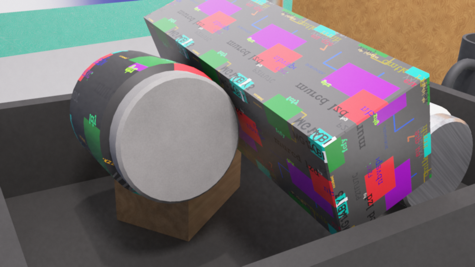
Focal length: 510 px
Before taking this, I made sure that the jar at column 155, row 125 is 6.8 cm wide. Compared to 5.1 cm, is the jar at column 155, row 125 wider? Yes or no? Yes
